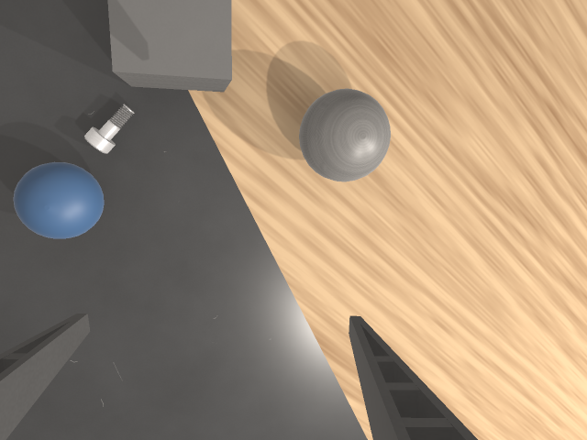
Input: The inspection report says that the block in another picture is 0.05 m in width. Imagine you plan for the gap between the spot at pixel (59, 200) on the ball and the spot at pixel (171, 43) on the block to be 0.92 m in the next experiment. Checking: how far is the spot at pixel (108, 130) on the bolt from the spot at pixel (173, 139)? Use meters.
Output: 0.04 m
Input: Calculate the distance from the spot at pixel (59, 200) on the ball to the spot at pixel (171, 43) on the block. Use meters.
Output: 0.1 m
